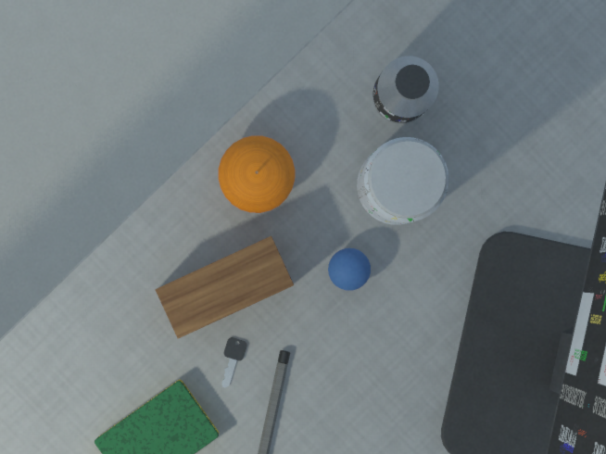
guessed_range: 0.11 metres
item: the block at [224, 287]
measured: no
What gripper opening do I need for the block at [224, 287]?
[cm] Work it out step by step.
Depth ≈ 178.8 cm
Edge pixels: (213, 263), (235, 312)
Span in pixels = √((235 - 213)² + (312 - 263)²) = 54 px
Focal length ≈ 1960 px
Physical span = depth · span in pixels / focal length = 178.8 · 54 / 1960 = 4.9 cm
